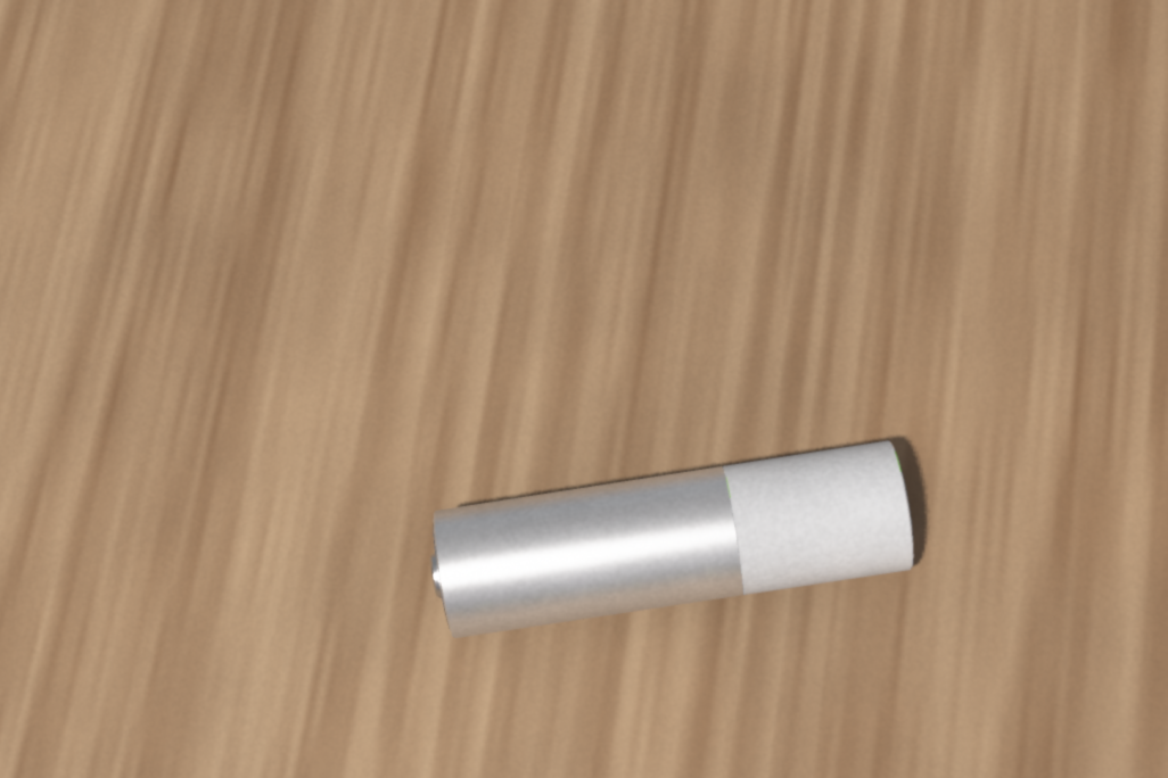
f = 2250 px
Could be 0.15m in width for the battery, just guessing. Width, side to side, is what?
About 0.018m.

